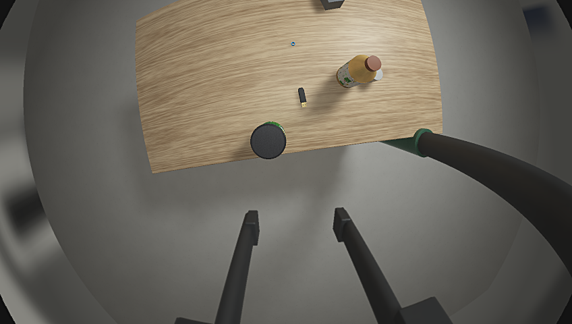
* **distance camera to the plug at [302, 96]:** 468 millimeters
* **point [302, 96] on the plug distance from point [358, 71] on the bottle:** 163 millimeters
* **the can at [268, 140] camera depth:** 392 millimeters
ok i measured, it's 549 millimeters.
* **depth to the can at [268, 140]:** 549 millimeters
